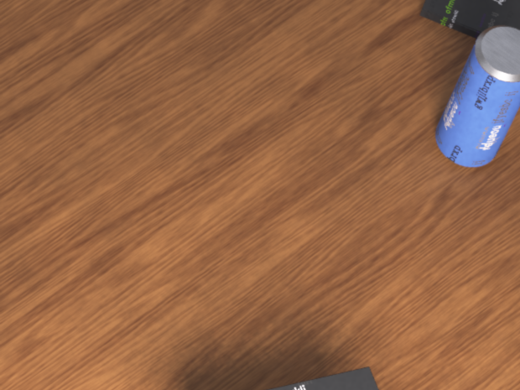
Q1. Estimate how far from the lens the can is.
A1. 2.97 m

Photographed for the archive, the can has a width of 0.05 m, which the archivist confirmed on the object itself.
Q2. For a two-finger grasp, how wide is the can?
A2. 0.05 m

